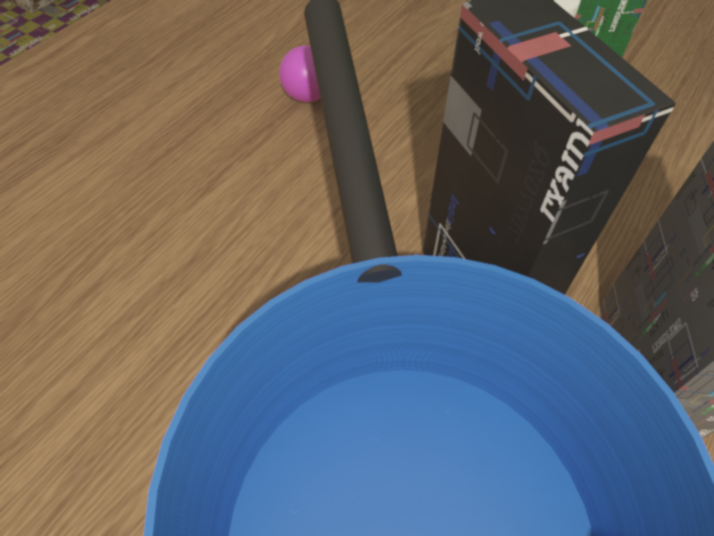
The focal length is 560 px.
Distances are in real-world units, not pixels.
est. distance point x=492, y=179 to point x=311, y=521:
7.8 inches.
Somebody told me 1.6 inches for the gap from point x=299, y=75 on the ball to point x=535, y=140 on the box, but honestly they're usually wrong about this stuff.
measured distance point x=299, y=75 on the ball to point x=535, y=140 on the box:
10.7 inches.
